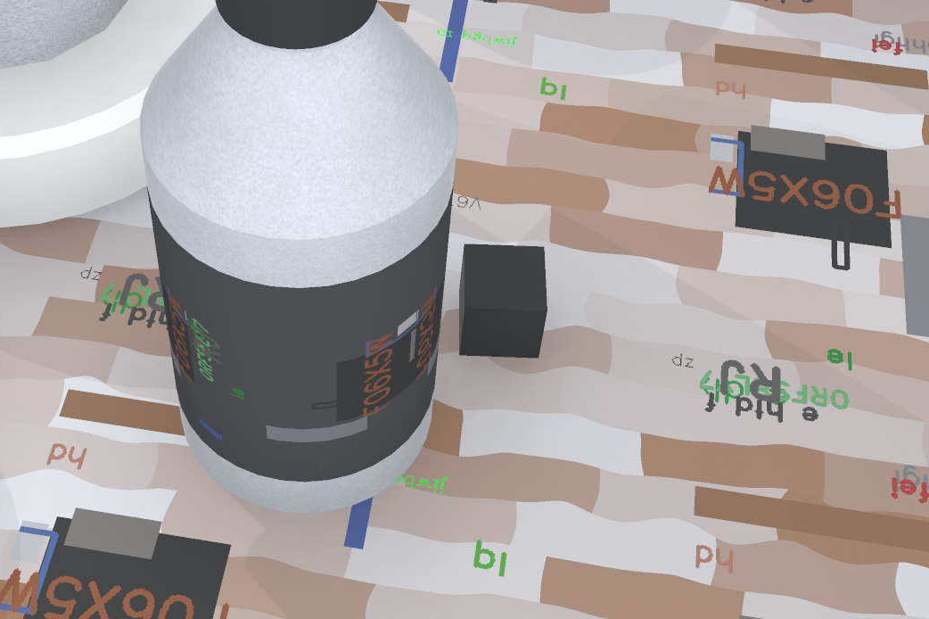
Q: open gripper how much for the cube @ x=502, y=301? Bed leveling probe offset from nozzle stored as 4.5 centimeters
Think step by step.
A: Distance ≈ 38.4 cm
Edge pixels: (460, 299), (547, 302)
Apparent size = √((547 - 460)² + (302 - 299)²) = 87 px
Focal length ≈ 1530 px
Physical size = distance · apparent size / focal length = 38.4 · 87 / 1530 = 2.2 cm
